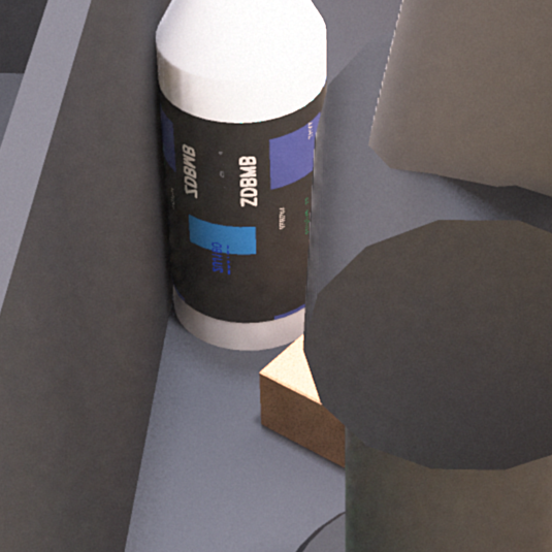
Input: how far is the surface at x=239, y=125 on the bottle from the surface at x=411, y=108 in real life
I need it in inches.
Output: Around 9.5 in.
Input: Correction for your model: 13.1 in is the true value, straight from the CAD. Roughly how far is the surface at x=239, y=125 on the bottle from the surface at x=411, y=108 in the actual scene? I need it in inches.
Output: 13.1 in.
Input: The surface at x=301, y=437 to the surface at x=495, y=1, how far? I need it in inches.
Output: Around 17.7 in.
